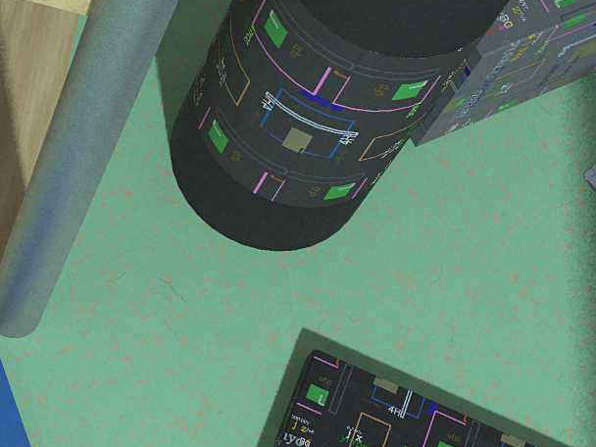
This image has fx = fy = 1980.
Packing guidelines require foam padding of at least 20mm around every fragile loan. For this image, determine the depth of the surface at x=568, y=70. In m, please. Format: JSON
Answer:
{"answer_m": 0.774}
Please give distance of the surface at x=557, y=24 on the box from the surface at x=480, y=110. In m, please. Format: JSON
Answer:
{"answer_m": 0.061}
